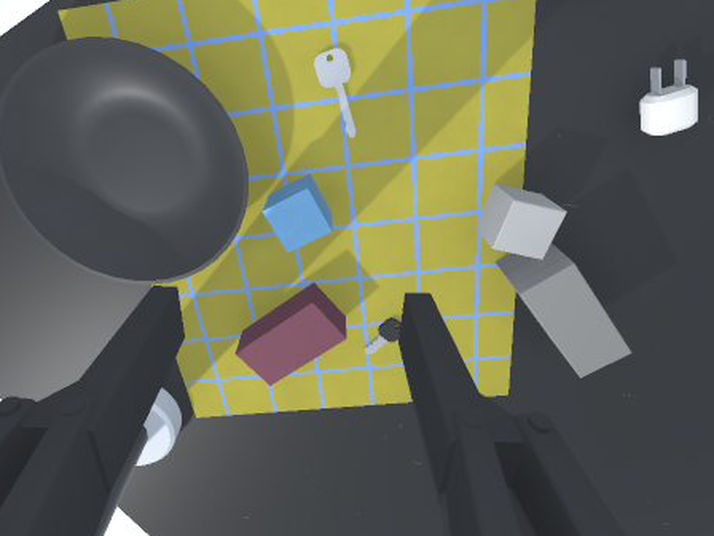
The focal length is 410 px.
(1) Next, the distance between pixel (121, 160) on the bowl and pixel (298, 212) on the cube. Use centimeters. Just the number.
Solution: 12.5
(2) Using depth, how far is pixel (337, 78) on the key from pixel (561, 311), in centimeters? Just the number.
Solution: 20.3
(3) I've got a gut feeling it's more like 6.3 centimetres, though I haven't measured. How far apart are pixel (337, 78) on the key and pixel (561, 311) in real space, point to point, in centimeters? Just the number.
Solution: 20.3
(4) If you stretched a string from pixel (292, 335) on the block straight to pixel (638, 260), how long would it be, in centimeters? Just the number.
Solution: 25.4
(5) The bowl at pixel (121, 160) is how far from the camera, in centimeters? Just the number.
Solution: 24.8
